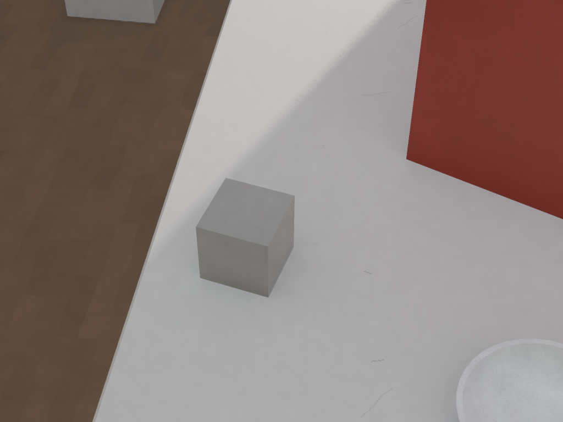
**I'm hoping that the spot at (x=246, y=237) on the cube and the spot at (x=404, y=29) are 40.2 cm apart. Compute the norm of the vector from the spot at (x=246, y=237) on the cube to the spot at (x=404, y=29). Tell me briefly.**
Looks like 28.8 cm.

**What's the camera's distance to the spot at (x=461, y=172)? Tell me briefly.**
Around 60.8 cm.

